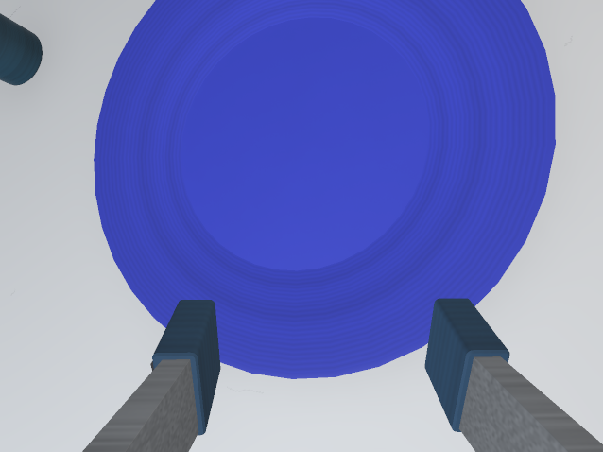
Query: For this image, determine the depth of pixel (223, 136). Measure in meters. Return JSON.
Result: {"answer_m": 0.251}
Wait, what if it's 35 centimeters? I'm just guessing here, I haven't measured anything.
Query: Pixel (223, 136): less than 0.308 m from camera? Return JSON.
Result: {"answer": true}
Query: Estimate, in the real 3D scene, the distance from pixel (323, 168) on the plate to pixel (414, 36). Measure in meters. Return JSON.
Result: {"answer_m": 0.087}
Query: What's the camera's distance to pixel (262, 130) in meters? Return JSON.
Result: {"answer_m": 0.243}
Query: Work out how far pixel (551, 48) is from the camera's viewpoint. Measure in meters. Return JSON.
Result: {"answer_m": 0.205}
